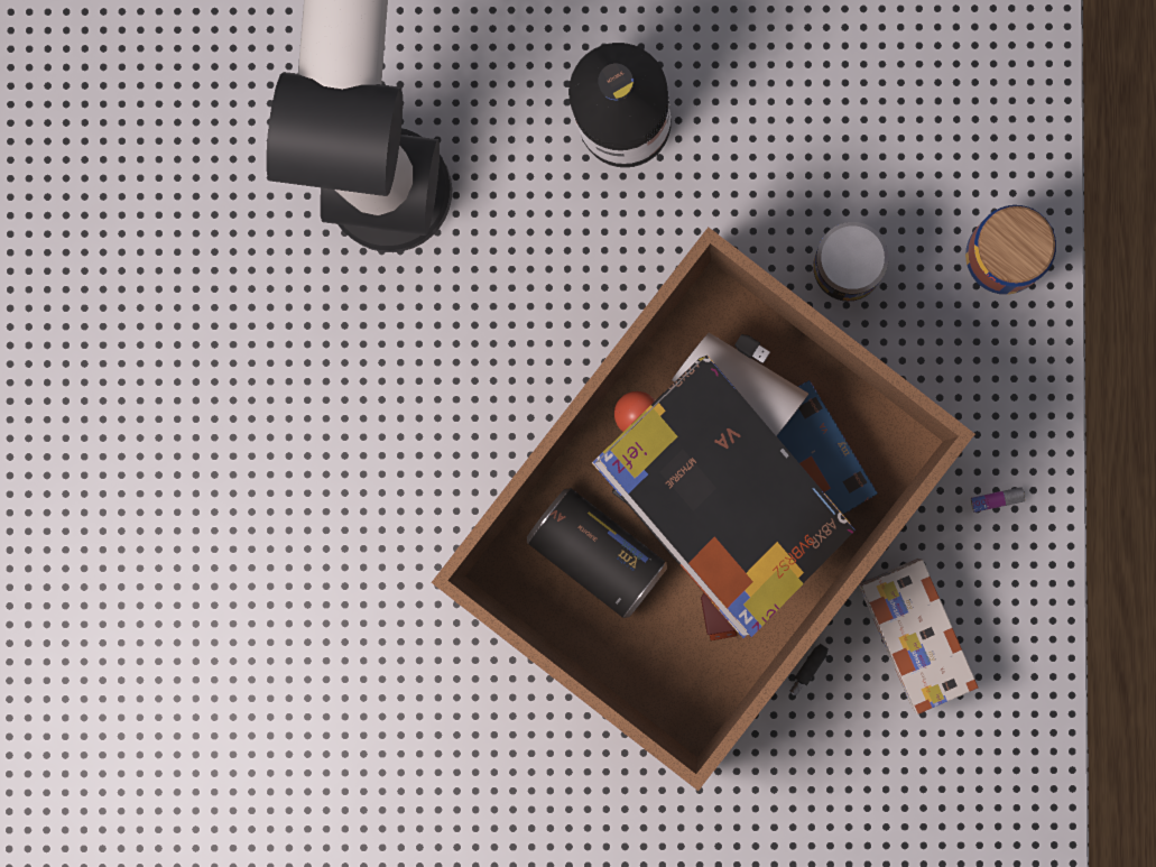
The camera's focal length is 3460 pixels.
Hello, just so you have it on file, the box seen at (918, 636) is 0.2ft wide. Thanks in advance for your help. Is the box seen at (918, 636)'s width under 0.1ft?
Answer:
no
